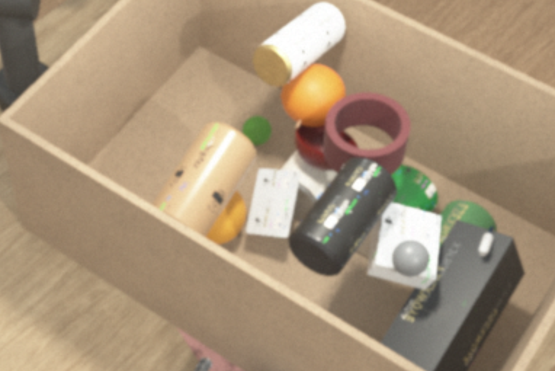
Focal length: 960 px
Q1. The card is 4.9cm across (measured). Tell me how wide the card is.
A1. 4.9cm

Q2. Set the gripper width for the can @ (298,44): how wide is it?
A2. 5cm

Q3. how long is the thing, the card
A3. 8.3cm

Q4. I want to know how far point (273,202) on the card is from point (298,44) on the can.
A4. 19.5cm

